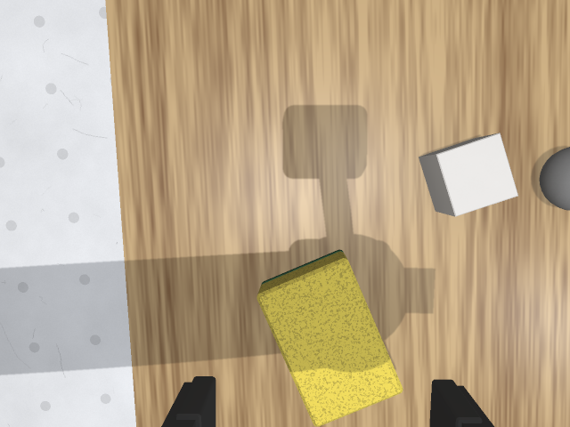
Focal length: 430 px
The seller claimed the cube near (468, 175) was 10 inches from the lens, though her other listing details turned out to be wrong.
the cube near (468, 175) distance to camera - 9 inches
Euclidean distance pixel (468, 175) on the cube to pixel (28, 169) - 11 inches
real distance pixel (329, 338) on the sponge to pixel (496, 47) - 8 inches
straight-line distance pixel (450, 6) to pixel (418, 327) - 8 inches
